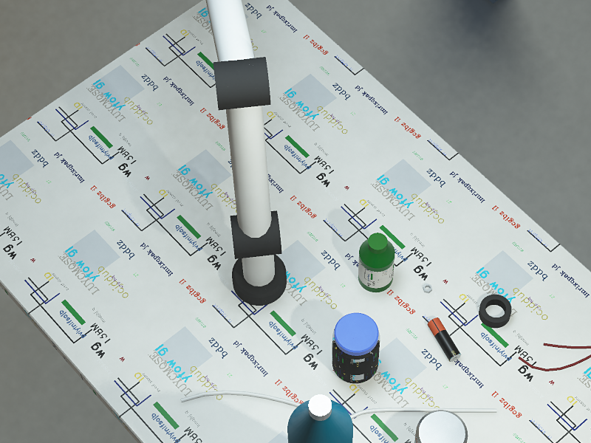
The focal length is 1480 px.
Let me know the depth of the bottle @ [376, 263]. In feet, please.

7.4

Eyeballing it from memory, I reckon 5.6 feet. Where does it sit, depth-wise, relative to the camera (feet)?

7.4

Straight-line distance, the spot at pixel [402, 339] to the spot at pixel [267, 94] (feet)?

1.7

